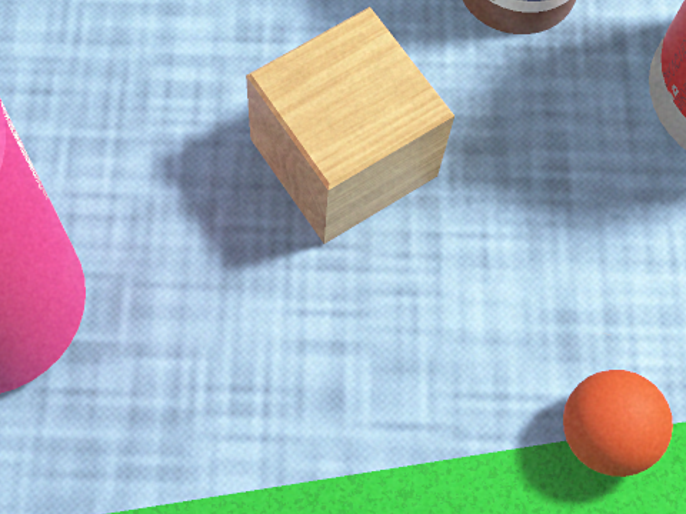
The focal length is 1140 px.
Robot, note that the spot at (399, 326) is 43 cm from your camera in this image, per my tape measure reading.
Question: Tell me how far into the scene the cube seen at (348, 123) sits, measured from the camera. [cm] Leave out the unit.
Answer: 40

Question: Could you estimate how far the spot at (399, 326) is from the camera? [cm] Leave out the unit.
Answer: 43

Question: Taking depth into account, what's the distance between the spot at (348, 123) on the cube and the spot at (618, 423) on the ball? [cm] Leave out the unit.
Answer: 14

